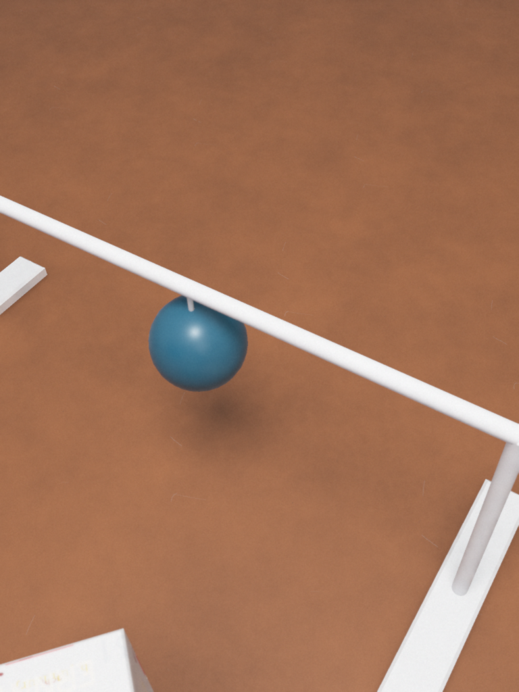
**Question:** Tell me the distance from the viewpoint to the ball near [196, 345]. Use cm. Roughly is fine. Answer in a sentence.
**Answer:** The camera is separated from the ball near [196, 345] by 39 centimeters.

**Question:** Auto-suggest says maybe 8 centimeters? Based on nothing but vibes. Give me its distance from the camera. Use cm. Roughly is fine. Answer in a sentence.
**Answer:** The range from the camera to the ball near [196, 345] is 39 centimeters.

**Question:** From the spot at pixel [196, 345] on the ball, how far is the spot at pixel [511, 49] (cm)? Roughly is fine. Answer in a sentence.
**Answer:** The vector from the spot at pixel [196, 345] on the ball to the spot at pixel [511, 49] has a length of 69 centimeters.

